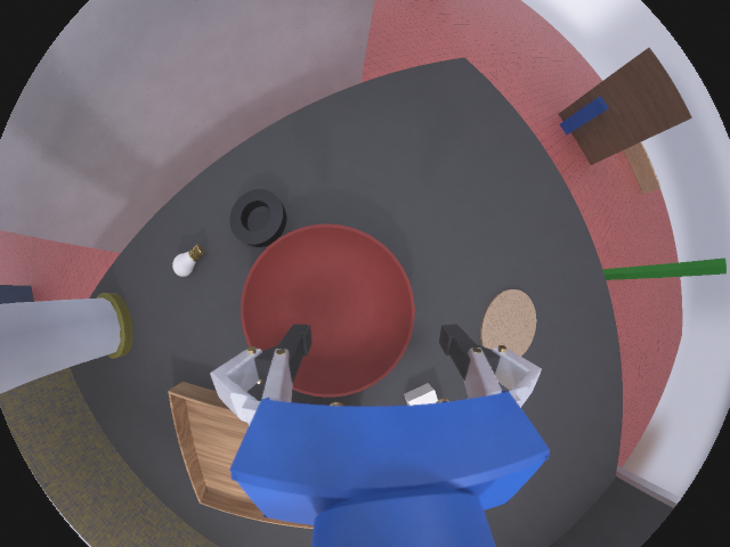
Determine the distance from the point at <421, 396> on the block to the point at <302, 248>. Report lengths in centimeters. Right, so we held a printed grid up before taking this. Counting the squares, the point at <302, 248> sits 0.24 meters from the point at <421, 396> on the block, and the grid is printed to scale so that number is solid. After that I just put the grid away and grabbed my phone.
24 cm
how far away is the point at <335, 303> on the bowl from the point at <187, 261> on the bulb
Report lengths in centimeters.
20.6 cm
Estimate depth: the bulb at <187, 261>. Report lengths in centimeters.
25.6 cm
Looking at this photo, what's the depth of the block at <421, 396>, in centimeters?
28.3 cm
